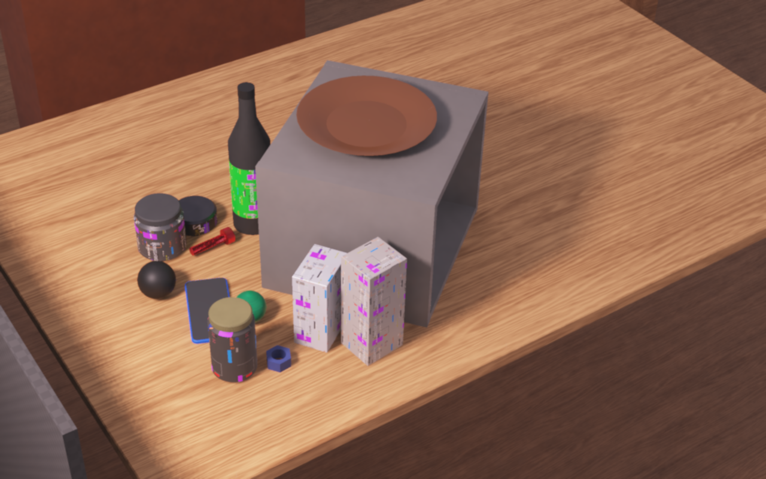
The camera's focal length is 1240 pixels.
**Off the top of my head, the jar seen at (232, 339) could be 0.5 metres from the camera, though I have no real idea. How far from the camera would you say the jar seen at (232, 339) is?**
1.95 metres.

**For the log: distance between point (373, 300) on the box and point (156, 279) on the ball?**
0.4 metres.

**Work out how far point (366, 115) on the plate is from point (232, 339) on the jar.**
0.46 metres.

